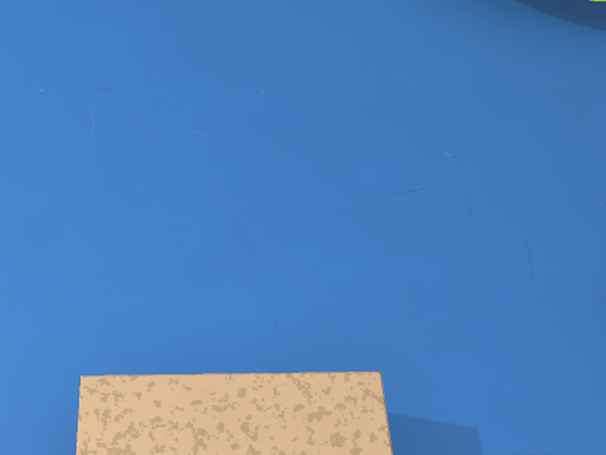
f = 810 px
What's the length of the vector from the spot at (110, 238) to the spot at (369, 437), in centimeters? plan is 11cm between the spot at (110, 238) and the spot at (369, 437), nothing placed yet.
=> About 12.6cm, straight-line.
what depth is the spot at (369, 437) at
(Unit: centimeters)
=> About 24.3cm.
